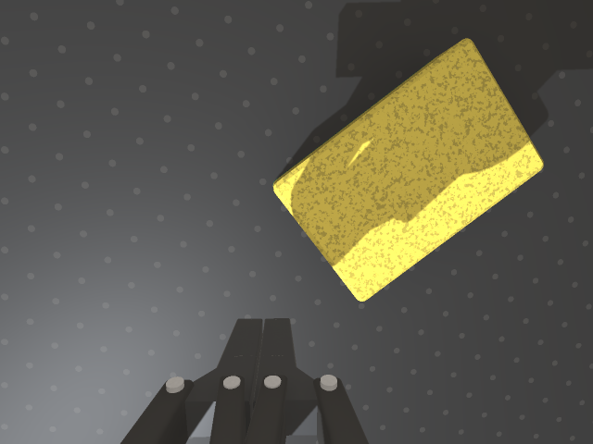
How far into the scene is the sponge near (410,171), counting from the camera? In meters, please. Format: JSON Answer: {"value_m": 0.15}
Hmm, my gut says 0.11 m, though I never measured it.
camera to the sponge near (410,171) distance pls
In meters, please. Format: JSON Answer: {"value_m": 0.15}
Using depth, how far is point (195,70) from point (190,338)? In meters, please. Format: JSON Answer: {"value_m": 0.138}
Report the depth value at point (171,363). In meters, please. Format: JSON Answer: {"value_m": 0.189}
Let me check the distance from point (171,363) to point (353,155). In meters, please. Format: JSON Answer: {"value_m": 0.147}
